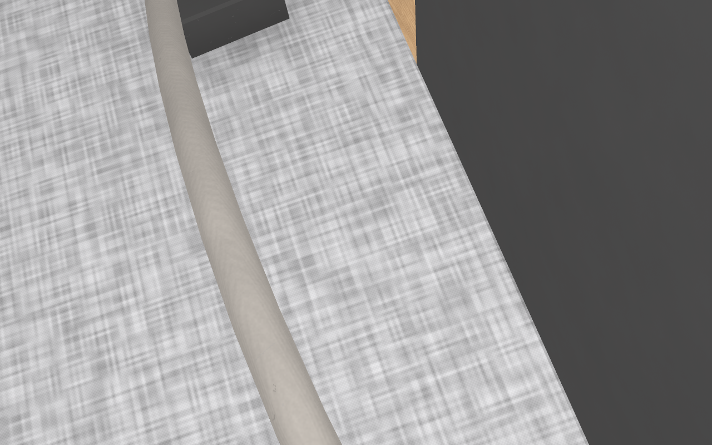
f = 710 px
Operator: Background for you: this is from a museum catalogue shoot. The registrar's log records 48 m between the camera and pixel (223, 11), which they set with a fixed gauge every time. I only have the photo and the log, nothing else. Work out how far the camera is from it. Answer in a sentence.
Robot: It looks closer to 48.4cm, so I'd double-check that 48 m.
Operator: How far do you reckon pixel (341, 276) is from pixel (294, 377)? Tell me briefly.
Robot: ~27.7cm
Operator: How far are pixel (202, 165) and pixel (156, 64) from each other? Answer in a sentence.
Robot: It comes to 5.8cm.
